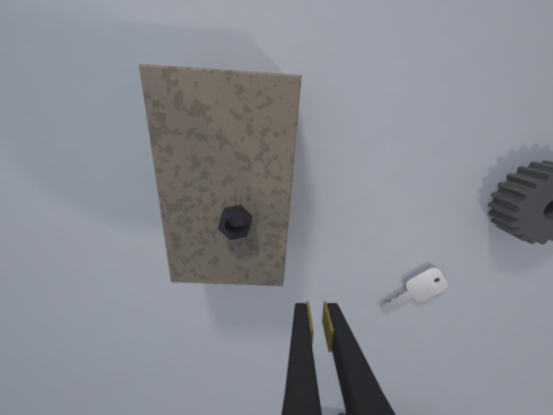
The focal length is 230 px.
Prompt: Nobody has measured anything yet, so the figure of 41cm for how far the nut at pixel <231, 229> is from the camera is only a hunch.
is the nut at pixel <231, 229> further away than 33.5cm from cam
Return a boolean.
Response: false

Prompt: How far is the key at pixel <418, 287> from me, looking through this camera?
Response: ~16.1cm

